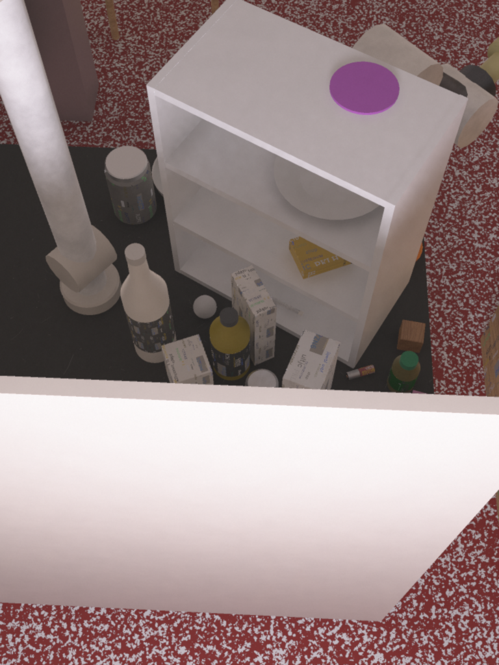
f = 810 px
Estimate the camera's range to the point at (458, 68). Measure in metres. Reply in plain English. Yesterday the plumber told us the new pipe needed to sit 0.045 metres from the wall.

The depth is 2.89 metres.

